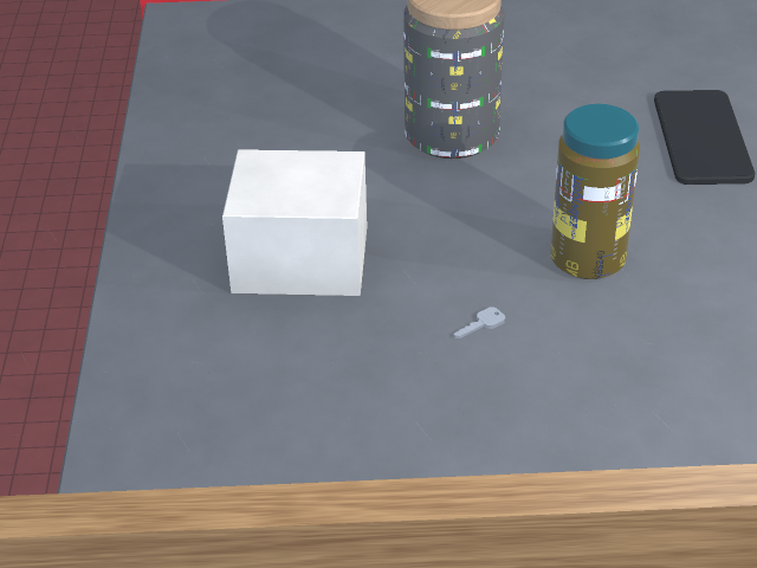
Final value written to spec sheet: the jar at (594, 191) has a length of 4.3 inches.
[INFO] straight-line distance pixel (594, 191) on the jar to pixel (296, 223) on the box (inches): 7
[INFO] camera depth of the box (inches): 32.7
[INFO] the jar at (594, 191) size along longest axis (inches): 4.3
